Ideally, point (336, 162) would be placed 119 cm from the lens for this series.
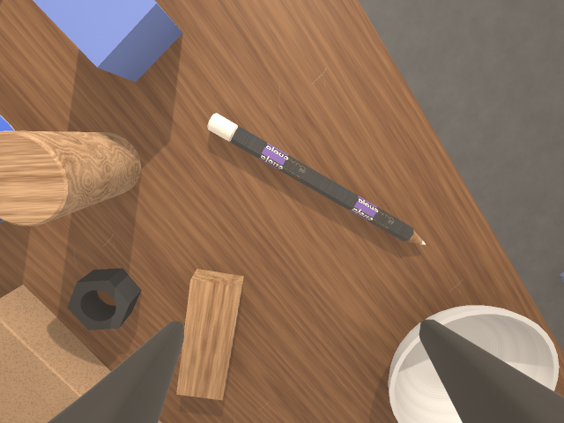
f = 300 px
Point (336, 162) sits 17.9 cm from the camera.
